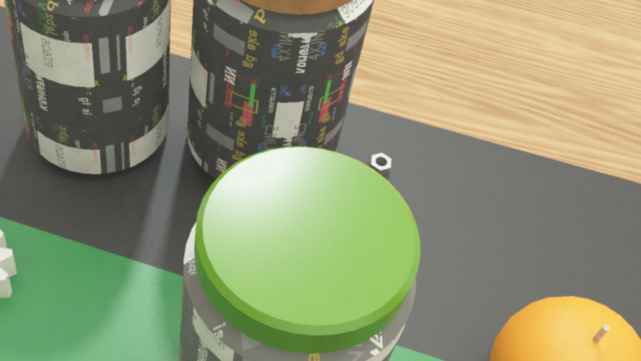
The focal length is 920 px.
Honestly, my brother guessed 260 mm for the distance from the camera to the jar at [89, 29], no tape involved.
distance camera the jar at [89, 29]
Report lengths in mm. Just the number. 354
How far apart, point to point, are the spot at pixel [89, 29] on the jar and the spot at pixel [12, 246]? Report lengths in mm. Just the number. 109
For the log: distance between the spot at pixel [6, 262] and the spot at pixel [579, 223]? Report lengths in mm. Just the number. 270
